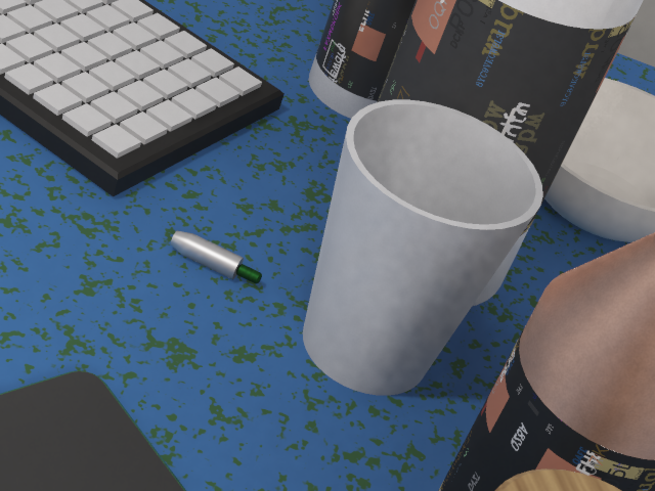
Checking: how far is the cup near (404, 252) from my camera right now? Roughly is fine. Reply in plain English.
About 50 cm from the camera.
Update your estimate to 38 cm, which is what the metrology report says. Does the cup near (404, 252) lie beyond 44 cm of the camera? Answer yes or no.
no
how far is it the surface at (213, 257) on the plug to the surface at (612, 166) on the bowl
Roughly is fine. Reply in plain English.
I get 20 cm.
